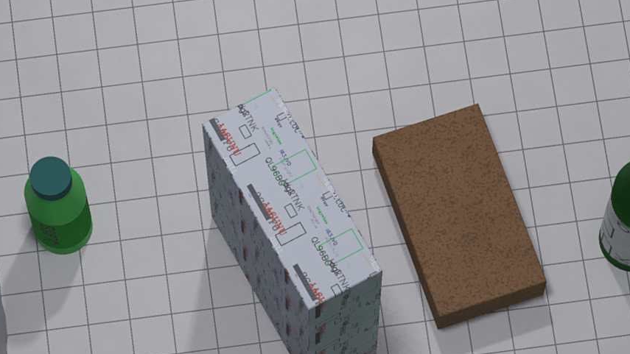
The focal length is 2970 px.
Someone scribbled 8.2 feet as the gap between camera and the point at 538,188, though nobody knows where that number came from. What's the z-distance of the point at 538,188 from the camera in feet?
7.5

